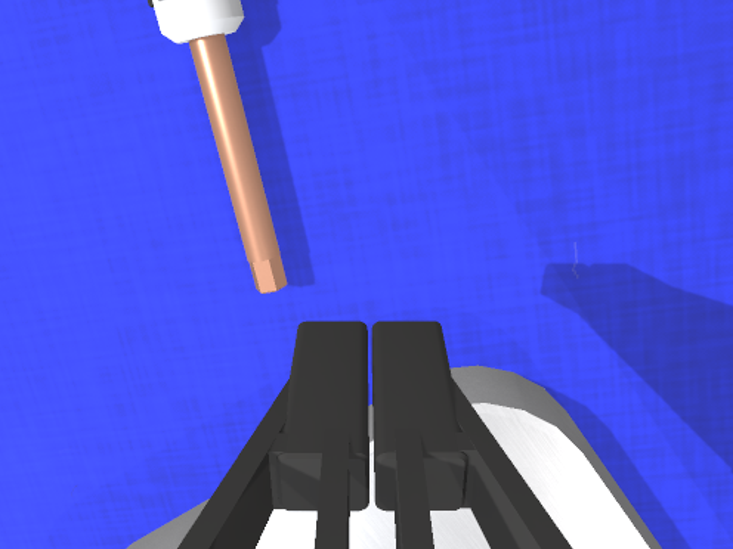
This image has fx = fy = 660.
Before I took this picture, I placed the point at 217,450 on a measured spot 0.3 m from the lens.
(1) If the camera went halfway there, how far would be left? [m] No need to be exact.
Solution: Going by the figure you gave, it's 0.15 m.
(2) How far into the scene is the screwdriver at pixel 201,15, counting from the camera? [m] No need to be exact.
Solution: The depth is 0.21 m.
